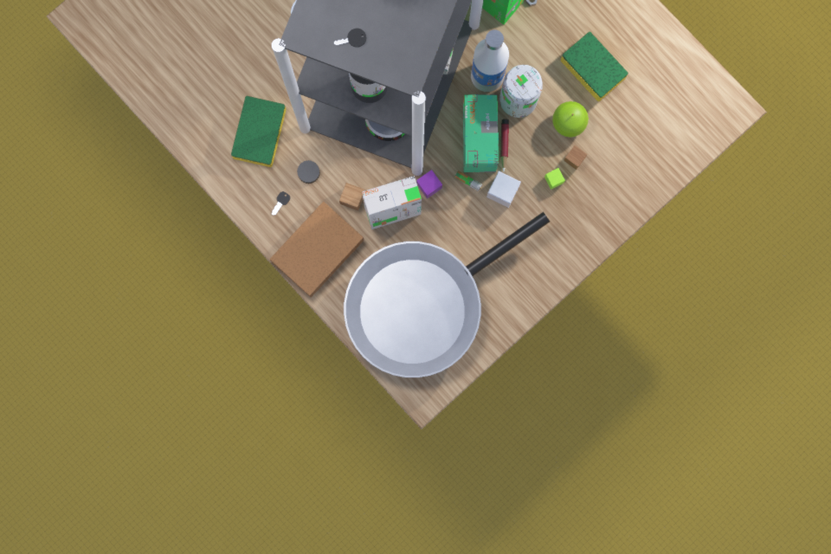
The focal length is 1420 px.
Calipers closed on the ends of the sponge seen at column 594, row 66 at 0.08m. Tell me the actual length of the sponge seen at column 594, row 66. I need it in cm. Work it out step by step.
Real size ≈ 8.0 cm (given)
Answer: 8.0 cm
